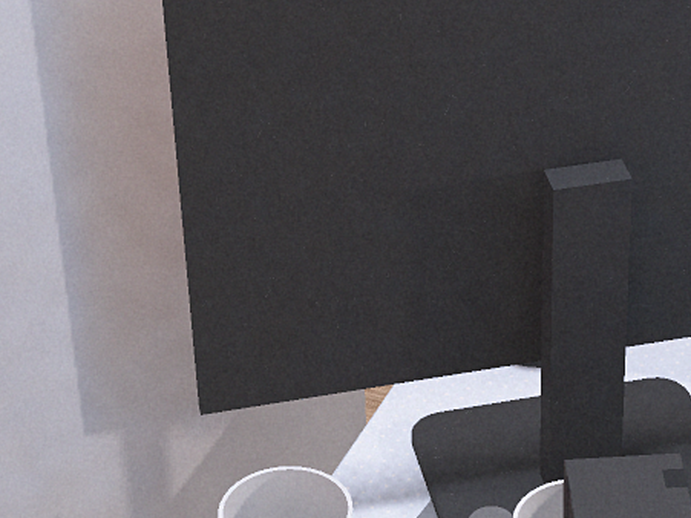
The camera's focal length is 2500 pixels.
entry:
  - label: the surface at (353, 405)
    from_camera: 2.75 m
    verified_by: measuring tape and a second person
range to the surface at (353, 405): 2.75 m.
